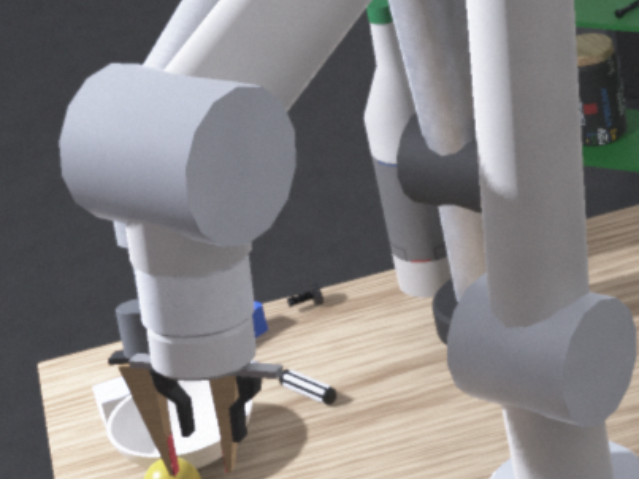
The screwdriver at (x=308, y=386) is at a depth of 7.2 feet.
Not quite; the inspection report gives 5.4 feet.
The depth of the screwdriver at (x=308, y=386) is 5.4 feet.
